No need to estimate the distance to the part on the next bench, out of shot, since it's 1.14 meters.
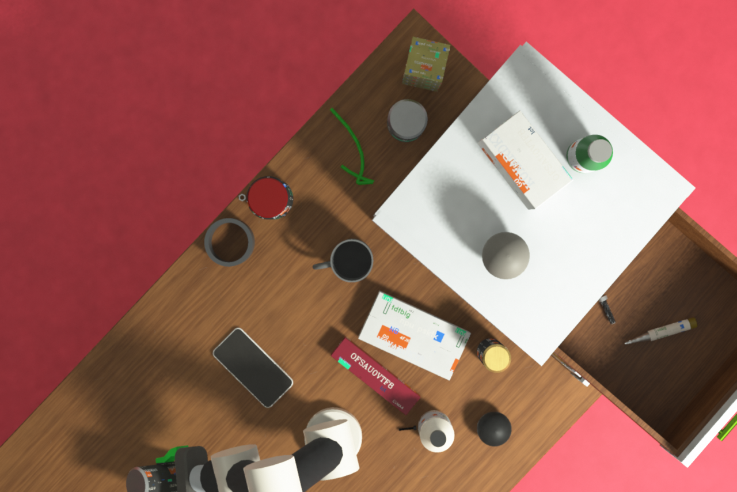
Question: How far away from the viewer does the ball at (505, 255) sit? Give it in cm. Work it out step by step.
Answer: Actual size ≈ 6.5 cm
Edge pixels: (482, 255), (529, 255)
Apparent size = 529 − 482 = 47 px
Focal length ≈ 1320 px
Depth = focal length × actual size ÷ apparent size = 1320 × 6.5 ÷ 47 = 182.6 cm
